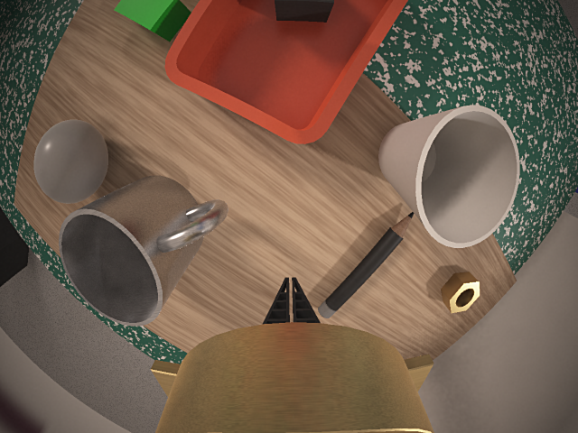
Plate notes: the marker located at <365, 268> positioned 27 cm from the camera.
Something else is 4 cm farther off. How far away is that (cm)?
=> 31 cm
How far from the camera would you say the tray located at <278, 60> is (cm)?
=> Approximately 20.7 cm
